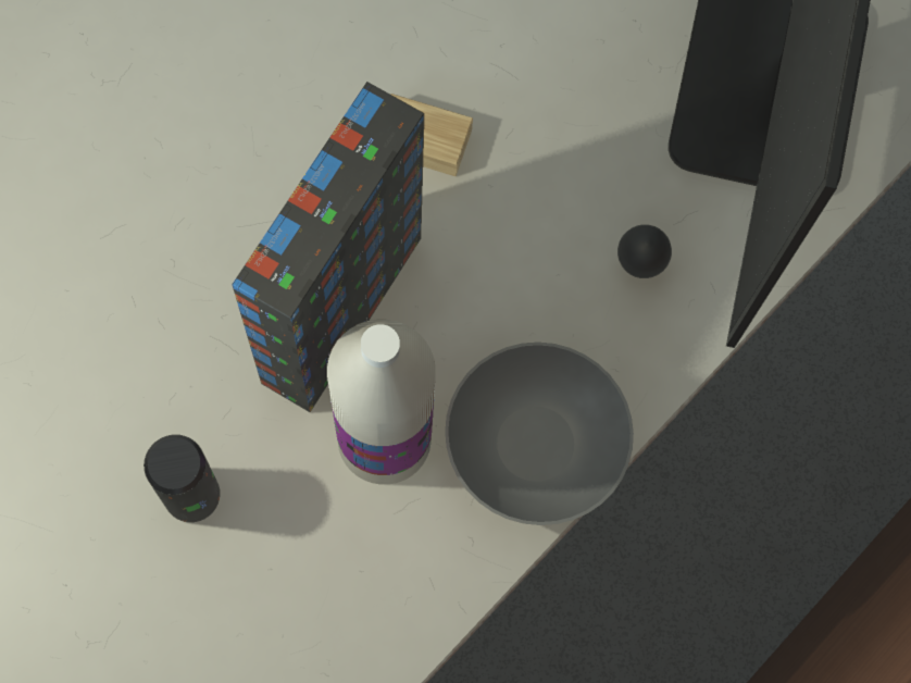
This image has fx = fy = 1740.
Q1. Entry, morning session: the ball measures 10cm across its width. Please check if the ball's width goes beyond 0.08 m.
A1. yes

